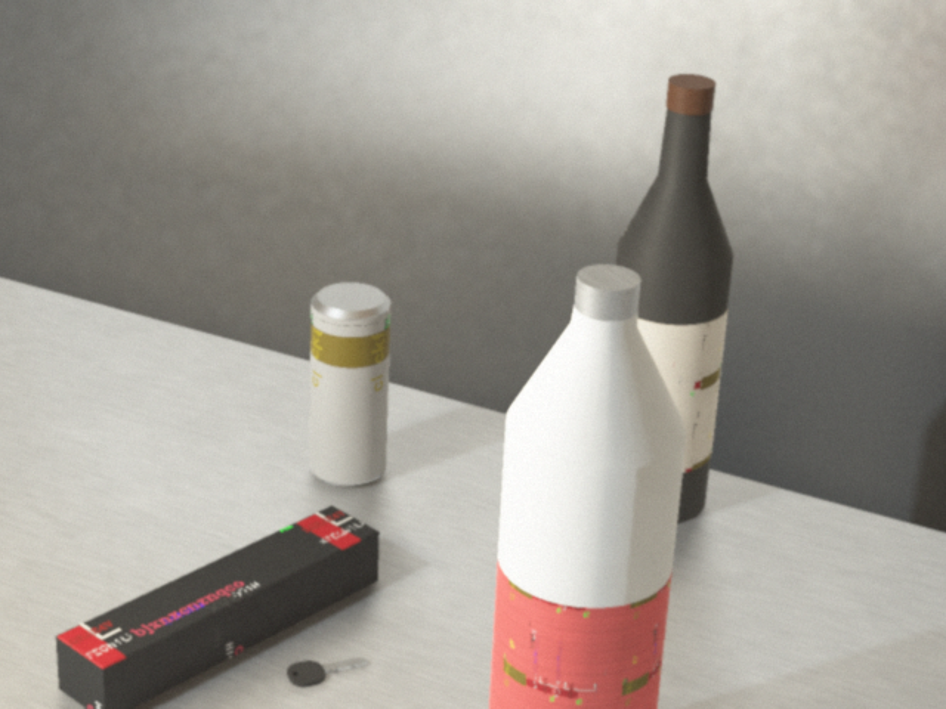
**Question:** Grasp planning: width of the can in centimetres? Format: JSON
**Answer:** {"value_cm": 5.2}

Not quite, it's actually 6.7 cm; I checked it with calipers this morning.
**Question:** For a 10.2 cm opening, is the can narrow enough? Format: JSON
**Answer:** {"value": true}

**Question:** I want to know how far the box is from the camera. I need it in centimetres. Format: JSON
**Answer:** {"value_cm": 147.7}

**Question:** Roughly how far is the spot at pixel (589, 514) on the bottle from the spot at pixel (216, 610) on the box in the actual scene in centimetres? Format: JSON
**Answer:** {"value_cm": 39.5}

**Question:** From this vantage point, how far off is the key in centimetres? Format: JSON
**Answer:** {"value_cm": 149.2}

